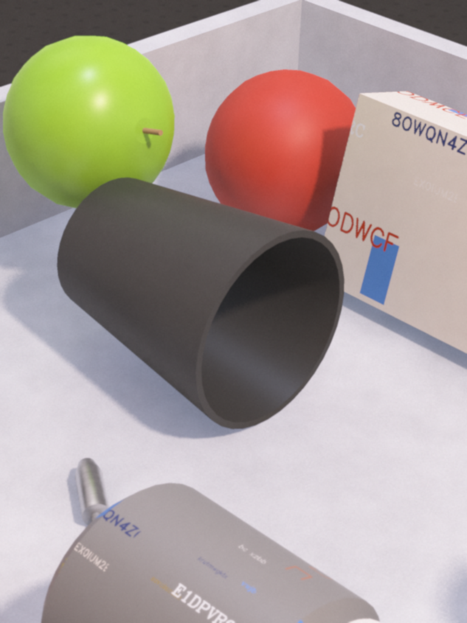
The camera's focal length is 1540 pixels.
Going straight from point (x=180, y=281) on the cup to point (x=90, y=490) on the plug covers 9 centimeters.
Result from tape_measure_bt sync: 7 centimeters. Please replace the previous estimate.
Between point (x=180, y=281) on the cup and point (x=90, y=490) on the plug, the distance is 7 centimeters.
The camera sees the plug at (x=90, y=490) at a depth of 46 centimeters.
